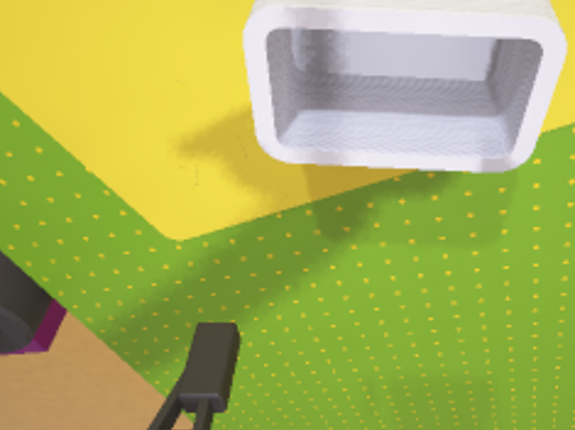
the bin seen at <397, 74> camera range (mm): 238
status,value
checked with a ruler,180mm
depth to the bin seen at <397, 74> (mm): 180
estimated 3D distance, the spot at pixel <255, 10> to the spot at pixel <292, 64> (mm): 53
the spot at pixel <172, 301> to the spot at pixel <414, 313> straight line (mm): 137
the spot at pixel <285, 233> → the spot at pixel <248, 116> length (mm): 72
